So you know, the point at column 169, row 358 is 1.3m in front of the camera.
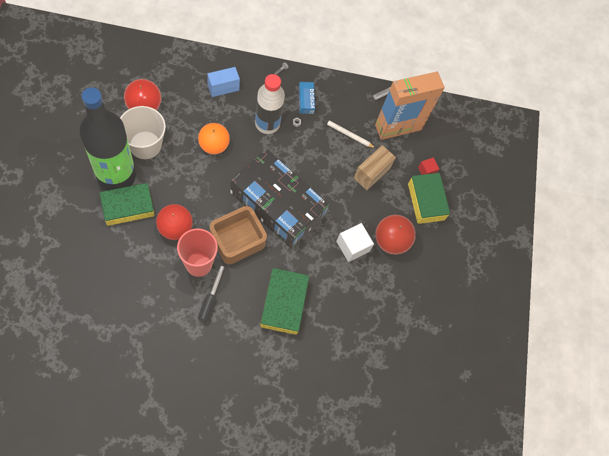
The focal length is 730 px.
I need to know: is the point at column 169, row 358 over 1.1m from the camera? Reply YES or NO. YES
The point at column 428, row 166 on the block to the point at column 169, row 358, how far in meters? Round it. 0.6m
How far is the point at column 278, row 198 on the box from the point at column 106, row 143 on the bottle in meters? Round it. 0.3m
